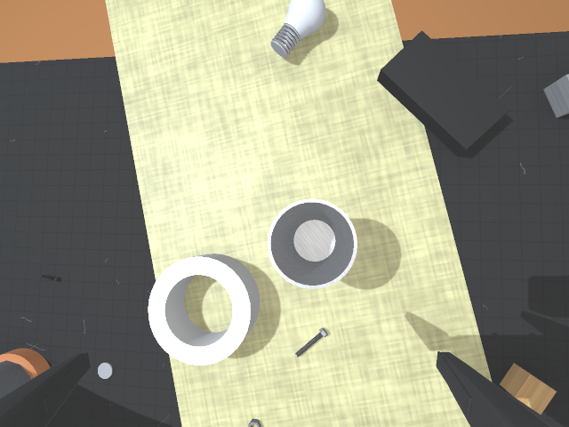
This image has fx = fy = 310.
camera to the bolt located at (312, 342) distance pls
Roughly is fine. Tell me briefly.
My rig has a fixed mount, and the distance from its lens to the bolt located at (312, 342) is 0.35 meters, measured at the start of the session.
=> The range from the camera to the bolt located at (312, 342) is 0.35 meters.
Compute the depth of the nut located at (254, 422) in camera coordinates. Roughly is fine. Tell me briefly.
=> Seen from the camera, the nut located at (254, 422) lies at a depth of 0.35 meters.
